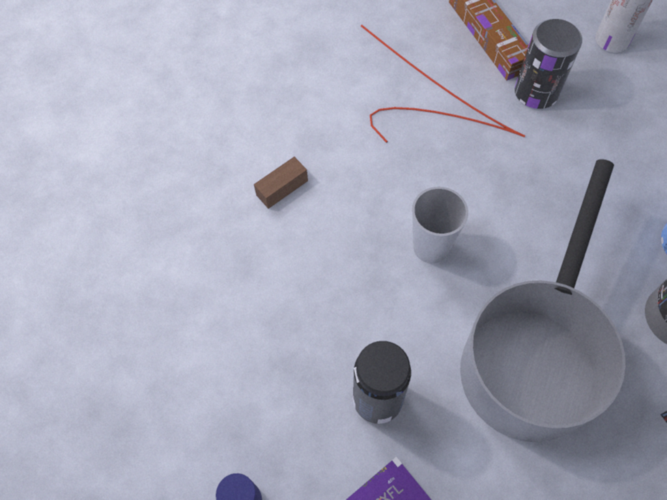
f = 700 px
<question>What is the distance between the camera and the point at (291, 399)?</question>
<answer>That's 85.4 cm.</answer>
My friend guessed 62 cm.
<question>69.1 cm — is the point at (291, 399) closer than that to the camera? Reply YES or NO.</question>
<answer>NO</answer>
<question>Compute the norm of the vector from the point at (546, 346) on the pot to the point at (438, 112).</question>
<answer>Approximately 37.6 cm.</answer>
